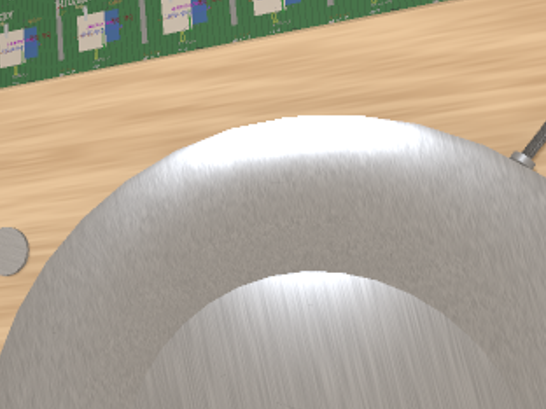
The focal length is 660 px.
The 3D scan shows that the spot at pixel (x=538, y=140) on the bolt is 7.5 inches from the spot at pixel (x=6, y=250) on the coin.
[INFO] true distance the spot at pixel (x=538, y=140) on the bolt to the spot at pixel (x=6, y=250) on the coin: 7.5 inches
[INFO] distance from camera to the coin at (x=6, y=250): 9.7 inches
